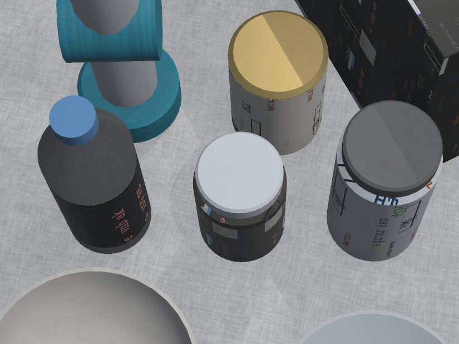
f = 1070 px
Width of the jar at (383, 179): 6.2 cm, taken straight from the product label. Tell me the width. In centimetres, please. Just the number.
6.2
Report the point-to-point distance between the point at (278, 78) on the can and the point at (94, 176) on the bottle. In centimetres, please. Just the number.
13.7
